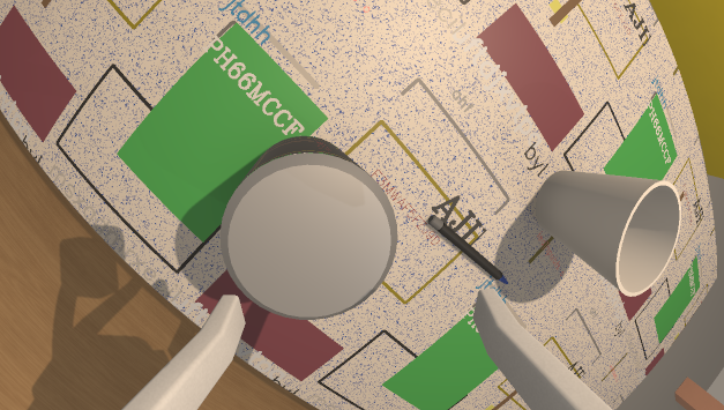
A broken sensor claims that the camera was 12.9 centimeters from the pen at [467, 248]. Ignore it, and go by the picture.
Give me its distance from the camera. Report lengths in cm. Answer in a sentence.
Along the camera's viewing axis, the pen at [467, 248] is 27.1 centimetres out.
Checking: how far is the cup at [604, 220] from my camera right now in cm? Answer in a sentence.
The z-distance from the camera to the cup at [604, 220] is 19.6 centimetres.
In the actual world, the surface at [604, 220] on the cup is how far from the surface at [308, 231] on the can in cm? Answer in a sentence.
The surface at [604, 220] on the cup and the surface at [308, 231] on the can are 18.9 centimetres apart.
